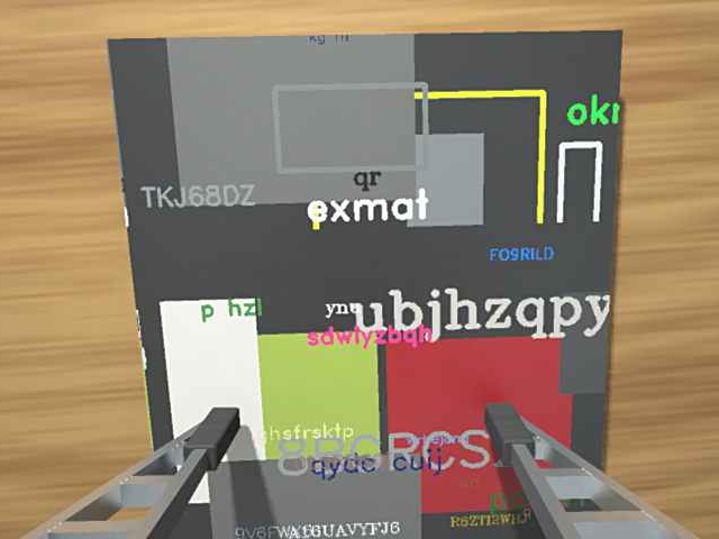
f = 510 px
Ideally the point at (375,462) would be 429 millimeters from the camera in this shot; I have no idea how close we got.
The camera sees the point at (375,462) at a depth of 158 millimeters.
